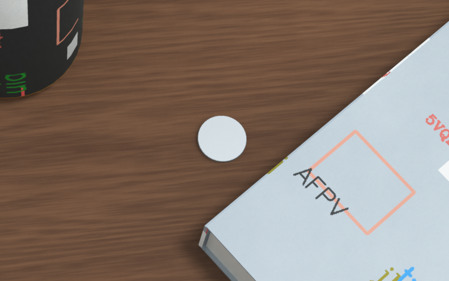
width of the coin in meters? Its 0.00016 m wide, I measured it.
I think there's been a mix-up: it looks like 0.021 m, not 0.00016 m.
